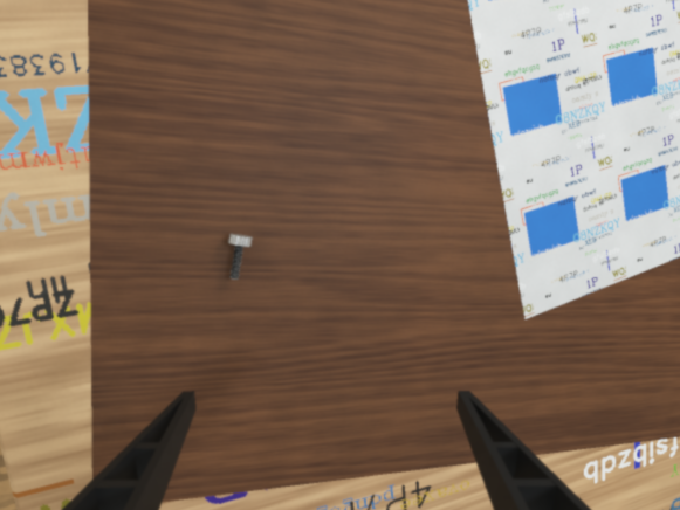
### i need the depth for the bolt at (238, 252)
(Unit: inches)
8.2

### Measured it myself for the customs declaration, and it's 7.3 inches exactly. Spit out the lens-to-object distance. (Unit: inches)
7.3

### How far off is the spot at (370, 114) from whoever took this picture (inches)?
7.9

